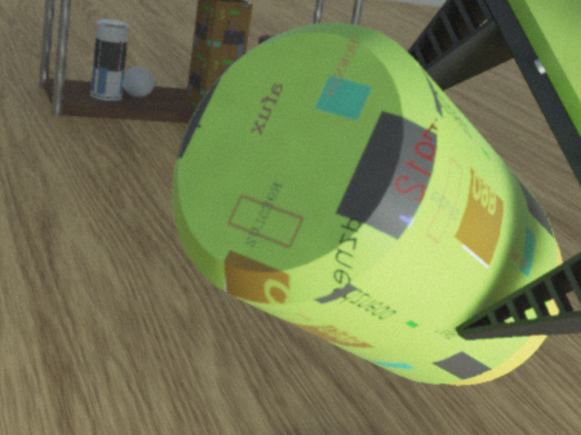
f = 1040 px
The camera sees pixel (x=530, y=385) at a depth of 104.4 cm.
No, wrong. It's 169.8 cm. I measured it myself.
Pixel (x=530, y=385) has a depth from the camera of 169.8 cm.
